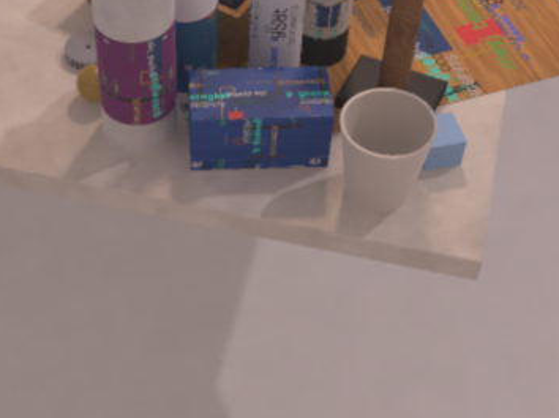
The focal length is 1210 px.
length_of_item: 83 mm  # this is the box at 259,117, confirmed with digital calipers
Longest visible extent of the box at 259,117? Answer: 83 mm.
